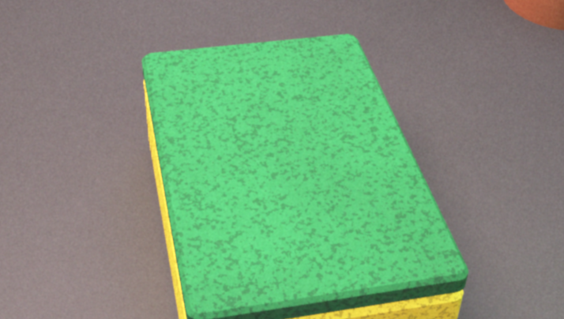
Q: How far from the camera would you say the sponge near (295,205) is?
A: Around 21.3 centimetres.
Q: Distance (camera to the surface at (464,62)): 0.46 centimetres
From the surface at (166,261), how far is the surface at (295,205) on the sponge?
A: The distance is about 4.7 centimetres.
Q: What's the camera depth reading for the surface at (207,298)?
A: Close to 19.2 centimetres.
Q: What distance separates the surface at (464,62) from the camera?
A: Roughly 31.2 centimetres. The 0.46 centimetres figure must have the wrong number or unit.
